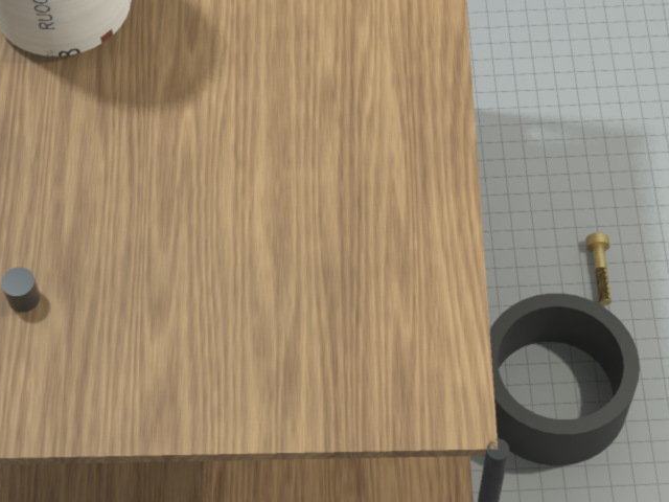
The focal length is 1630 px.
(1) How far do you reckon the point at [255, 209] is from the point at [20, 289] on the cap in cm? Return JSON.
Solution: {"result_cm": 11.3}
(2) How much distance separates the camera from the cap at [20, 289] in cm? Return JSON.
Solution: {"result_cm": 70.9}
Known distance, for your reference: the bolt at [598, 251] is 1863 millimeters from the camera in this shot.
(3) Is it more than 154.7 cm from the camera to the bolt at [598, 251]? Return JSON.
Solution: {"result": true}
